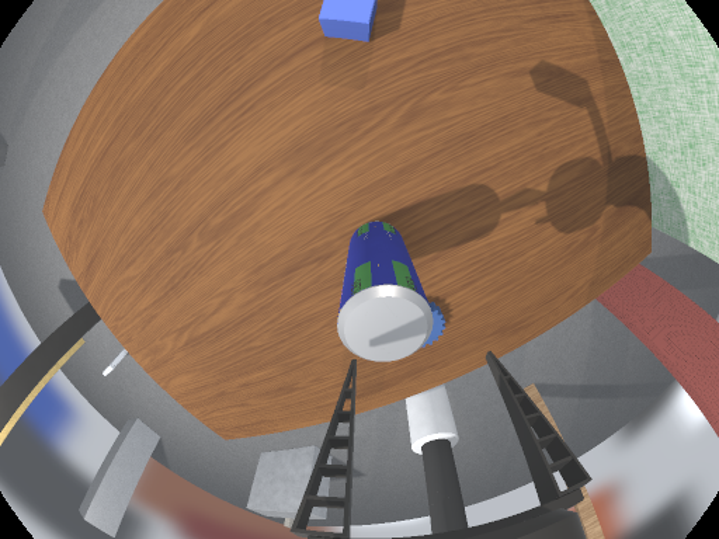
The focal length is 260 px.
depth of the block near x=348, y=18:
136 millimeters
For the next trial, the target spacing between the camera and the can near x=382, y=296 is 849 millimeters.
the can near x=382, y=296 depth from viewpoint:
128 millimeters
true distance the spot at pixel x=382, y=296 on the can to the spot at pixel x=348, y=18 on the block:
207 millimeters
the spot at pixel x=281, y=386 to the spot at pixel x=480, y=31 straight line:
506 millimeters
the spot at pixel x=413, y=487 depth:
1962 millimeters
